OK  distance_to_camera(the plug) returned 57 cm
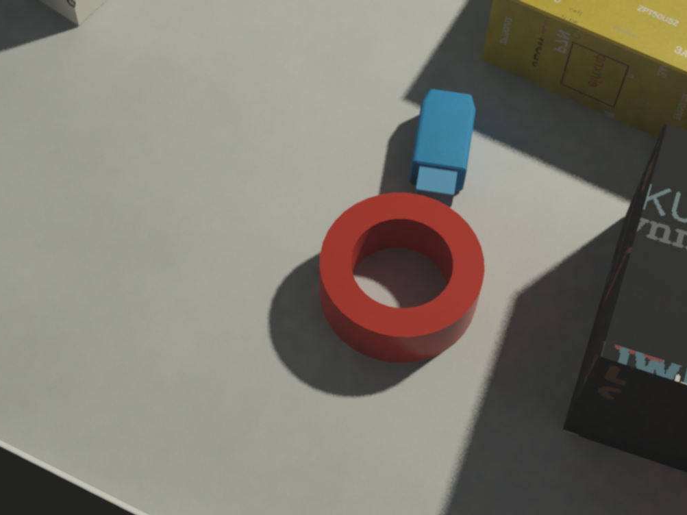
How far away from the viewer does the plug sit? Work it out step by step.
Distance from the camera = 57.0 cm (as stated)
There's nothing to calculate: the depth is 57.0 cm.
